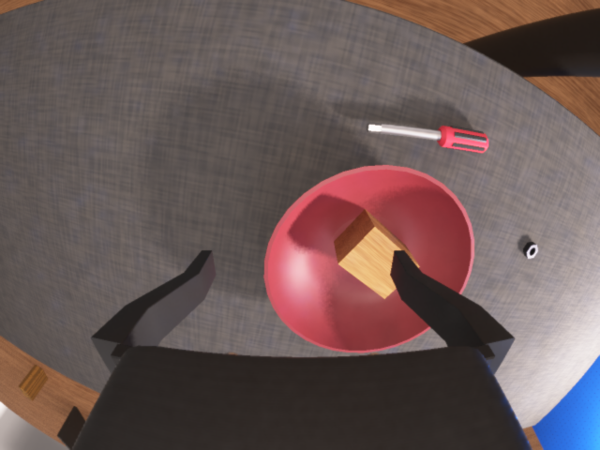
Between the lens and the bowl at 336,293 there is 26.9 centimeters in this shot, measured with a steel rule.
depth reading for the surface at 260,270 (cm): 26.8
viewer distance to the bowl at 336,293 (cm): 26.9
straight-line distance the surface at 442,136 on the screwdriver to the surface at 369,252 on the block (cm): 10.9
